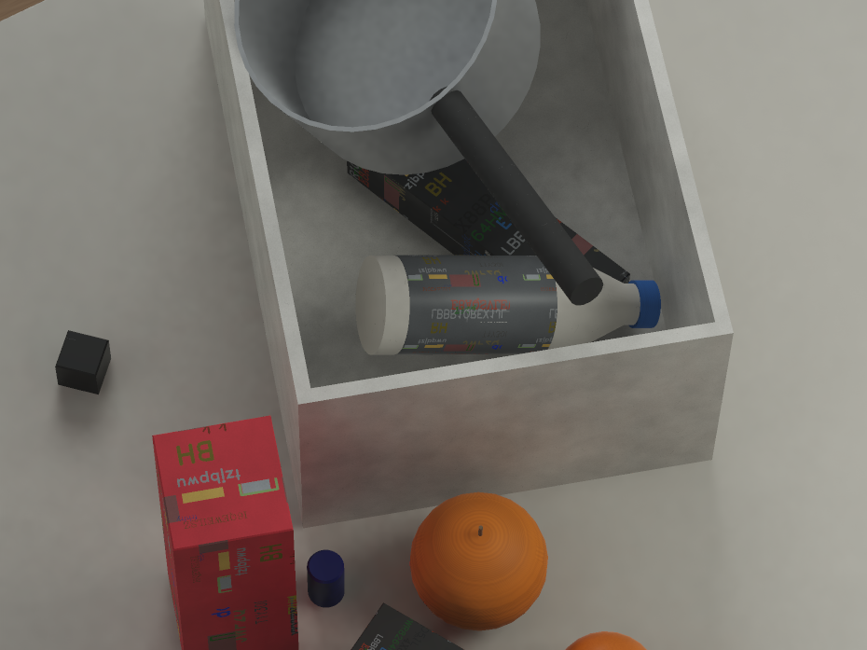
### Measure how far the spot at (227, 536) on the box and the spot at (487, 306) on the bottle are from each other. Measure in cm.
26 centimetres

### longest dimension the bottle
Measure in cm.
19 centimetres

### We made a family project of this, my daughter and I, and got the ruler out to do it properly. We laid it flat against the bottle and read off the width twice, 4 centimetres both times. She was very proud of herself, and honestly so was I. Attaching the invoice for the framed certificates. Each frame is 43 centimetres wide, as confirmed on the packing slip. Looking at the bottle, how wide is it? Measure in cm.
4 centimetres

